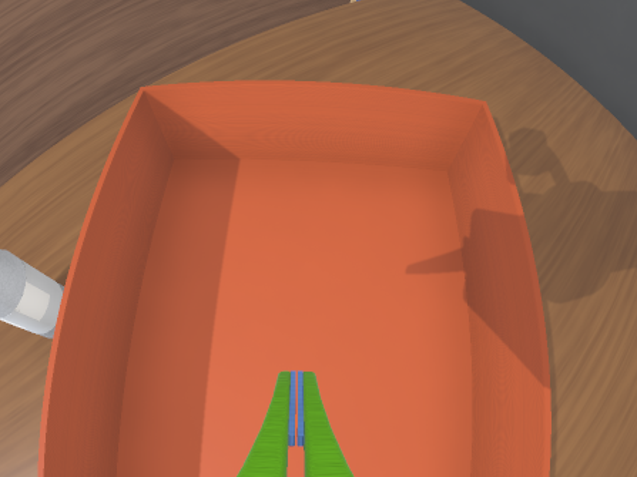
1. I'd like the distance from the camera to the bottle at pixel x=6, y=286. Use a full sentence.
The camera depth at the bottle at pixel x=6, y=286 is 5.5 inches.
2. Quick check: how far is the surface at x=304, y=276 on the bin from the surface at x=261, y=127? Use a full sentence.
The Euclidean distance from the surface at x=304, y=276 on the bin to the surface at x=261, y=127 measures 4.3 inches.
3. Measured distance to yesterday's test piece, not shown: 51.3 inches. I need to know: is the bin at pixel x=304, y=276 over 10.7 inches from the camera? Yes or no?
no
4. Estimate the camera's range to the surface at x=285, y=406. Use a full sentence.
Seen from the camera, the surface at x=285, y=406 lies at a depth of 3.6 inches.
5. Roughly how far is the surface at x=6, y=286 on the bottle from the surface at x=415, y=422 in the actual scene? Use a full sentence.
From the surface at x=6, y=286 on the bottle to the surface at x=415, y=422 it is 10.1 inches.
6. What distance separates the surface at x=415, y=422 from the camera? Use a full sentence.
Measured from the camera, the surface at x=415, y=422 is 7.5 inches away.
